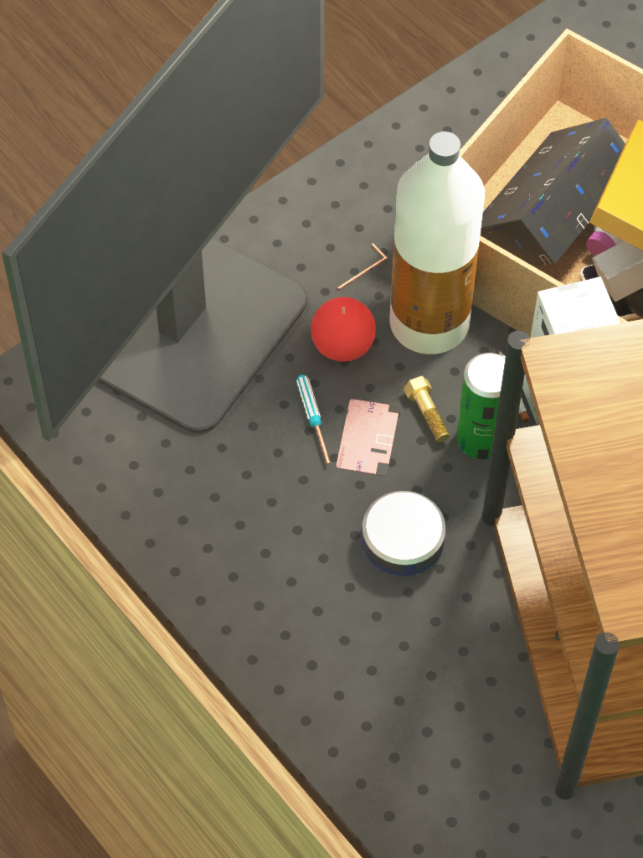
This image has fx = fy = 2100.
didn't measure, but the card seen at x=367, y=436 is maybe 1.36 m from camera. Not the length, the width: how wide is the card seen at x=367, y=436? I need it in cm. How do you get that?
Distance from the camera ≈ 222.9 cm
Opposite edges: (343, 432), (392, 441)
Apparent size = √((392 - 343)² + (441 - 432)²) = 50 px
Real size = distance from the camera · apparent size / focal length = 222.9 · 50 / 2100 = 5.3 cm
